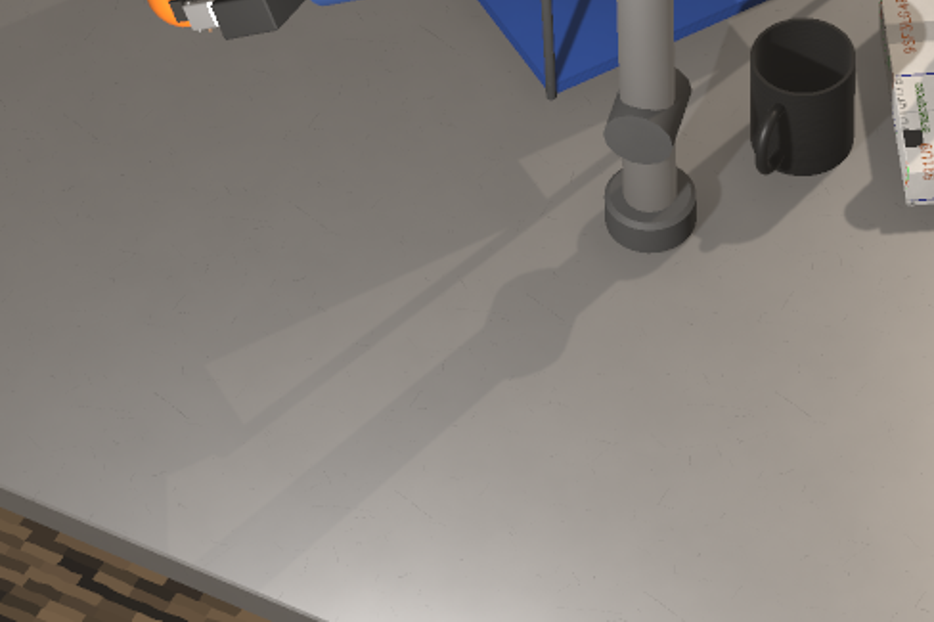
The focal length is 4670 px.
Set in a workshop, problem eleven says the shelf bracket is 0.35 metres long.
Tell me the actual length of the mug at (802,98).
0.12 metres end to end.

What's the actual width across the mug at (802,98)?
I'd estimate 0.08 metres.

